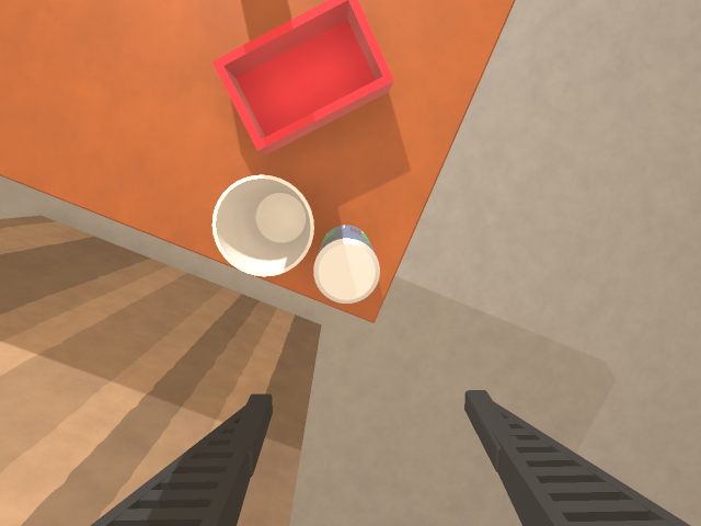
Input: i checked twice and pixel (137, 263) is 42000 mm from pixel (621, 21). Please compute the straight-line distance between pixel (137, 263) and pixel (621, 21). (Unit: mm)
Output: It looks closer to 1560 mm, so I'd double-check that 42000 mm.
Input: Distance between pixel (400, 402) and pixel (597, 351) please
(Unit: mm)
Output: It's about 665 mm.
